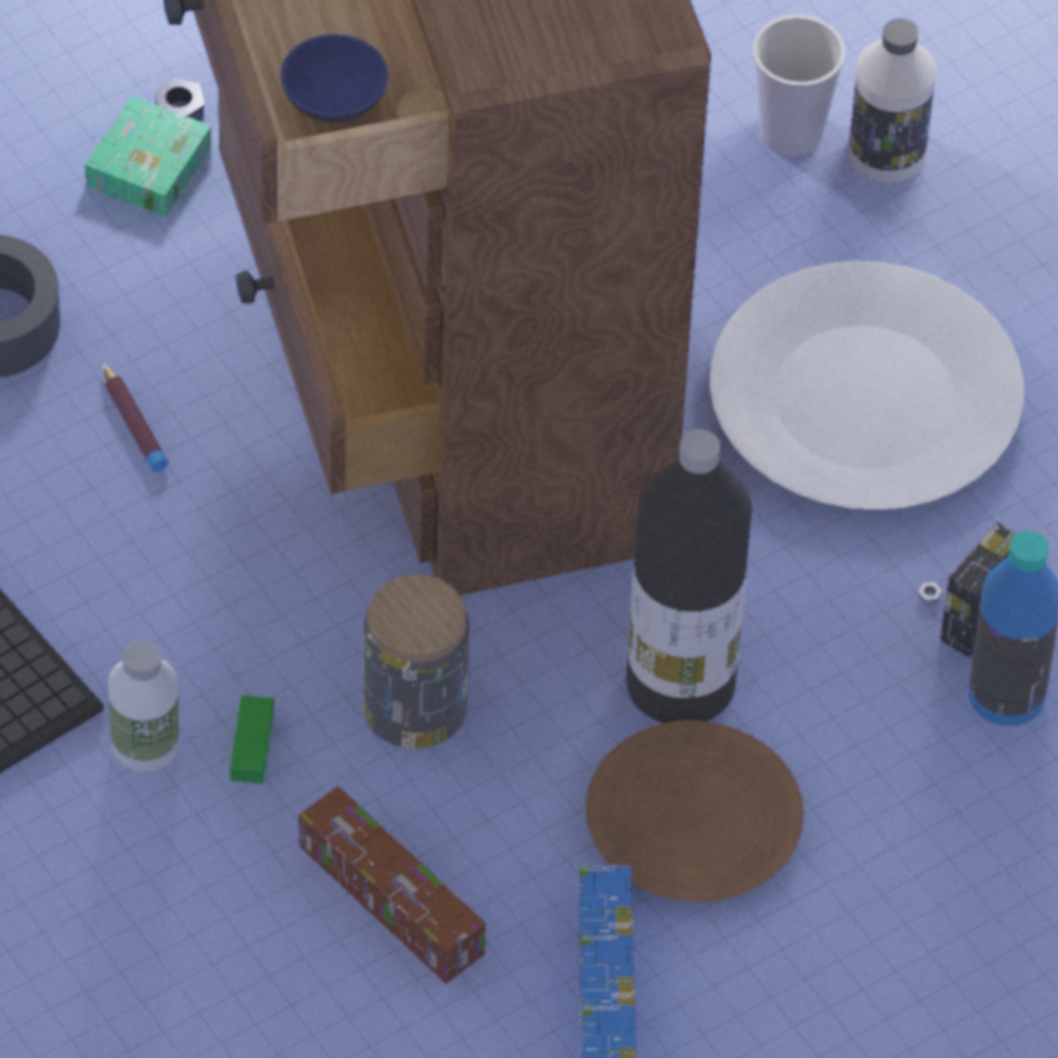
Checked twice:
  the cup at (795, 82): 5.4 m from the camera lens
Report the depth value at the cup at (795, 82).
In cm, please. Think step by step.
Distance = 540.0 cm (your figure)
There's nothing to calculate: the depth is 540.0 cm.
